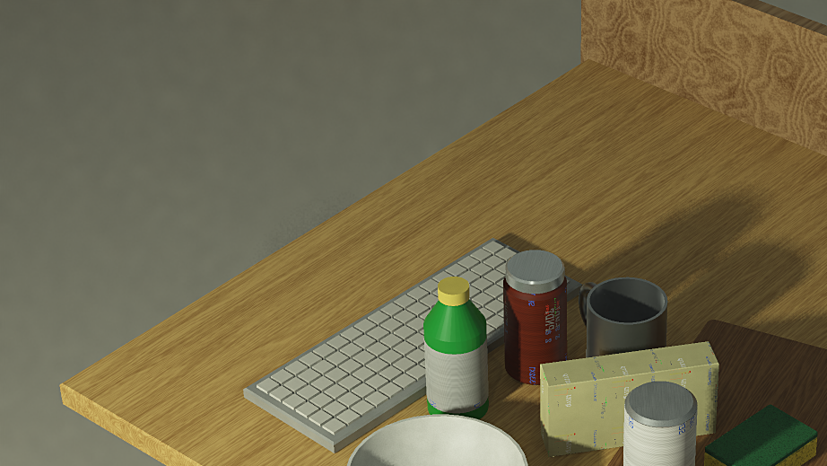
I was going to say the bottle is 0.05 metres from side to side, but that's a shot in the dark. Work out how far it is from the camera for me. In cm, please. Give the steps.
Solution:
True size ≈ 5.9 cm
Edge pixels: (424, 349), (486, 347)
Apparent size = √((486 - 424)² + (349 - 347)²) = 62 px
Focal length ≈ 2260 px
Depth = focal length × true size / apparent size = 2260 × 5.9 / 62 = 215.1 cm
